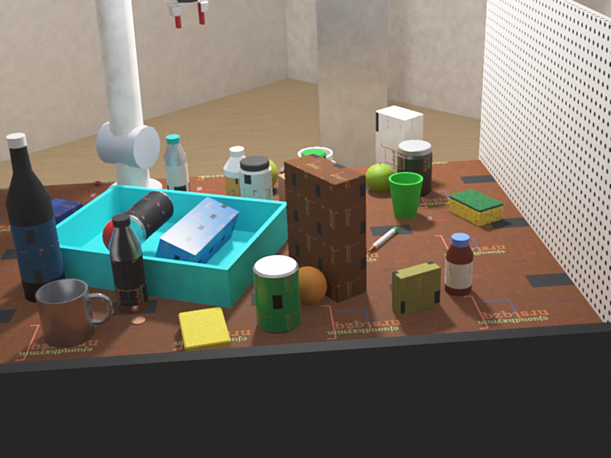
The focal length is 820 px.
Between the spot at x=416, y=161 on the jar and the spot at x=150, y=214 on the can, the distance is 602 millimeters.
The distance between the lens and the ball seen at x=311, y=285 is 1386 millimeters.
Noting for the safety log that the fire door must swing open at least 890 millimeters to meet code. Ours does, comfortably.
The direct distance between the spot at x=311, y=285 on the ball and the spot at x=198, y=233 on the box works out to 273 millimeters.
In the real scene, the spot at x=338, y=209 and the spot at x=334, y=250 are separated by 76 millimeters, point to point.
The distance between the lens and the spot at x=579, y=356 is 982 millimeters.
